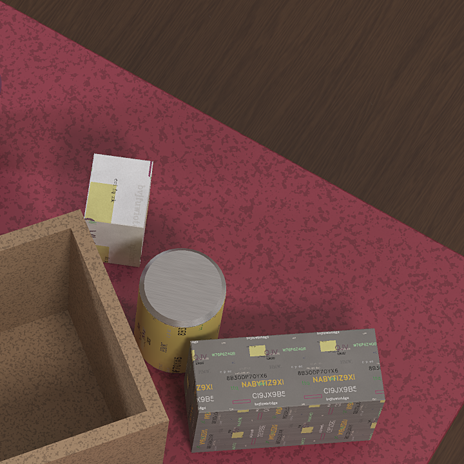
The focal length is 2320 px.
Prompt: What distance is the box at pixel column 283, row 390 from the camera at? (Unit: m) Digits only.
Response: 1.94

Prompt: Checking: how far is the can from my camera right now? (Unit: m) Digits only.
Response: 1.96

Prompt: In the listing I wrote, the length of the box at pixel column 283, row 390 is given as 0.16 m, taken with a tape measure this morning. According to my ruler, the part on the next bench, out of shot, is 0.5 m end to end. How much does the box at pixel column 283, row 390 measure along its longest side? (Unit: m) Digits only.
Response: 0.16

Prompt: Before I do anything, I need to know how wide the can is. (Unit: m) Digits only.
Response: 0.07

